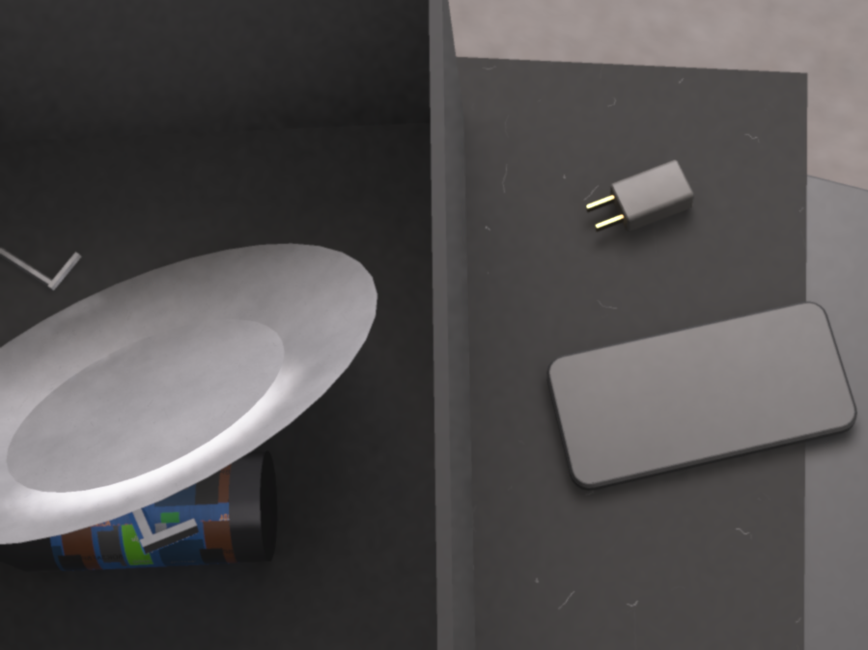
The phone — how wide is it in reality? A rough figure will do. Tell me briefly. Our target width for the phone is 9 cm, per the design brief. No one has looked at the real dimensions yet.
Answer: 7 cm or so.
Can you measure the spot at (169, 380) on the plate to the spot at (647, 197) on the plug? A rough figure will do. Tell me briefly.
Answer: About 27 cm apart.
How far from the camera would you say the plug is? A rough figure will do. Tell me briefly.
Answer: Somewhere near 101 cm.
